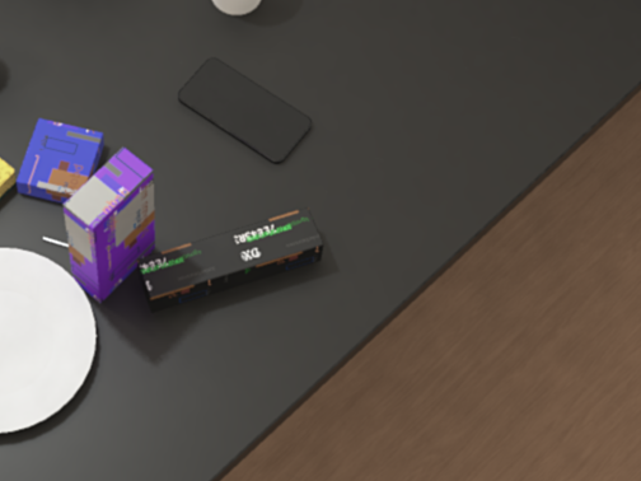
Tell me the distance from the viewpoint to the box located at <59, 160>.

1.82 m

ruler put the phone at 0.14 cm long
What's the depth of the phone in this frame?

1.86 m

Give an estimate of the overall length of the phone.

About 0.14 m, going by the photo. Is 0.14 cm a typo?

